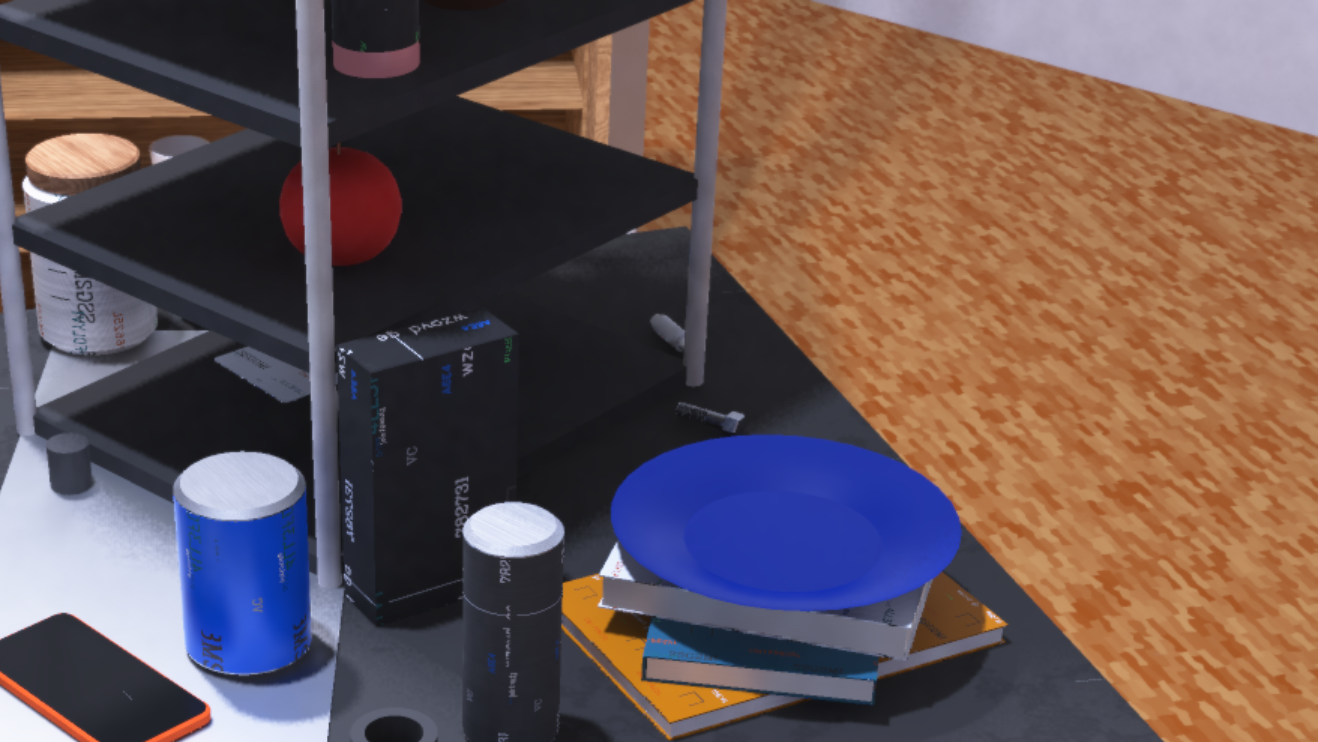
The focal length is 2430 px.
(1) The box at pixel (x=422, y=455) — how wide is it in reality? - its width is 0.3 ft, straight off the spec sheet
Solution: 0.3 ft.
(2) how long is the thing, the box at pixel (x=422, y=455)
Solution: Roughly 0.5 ft.
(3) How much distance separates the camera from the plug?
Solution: Roughly 5 ft.
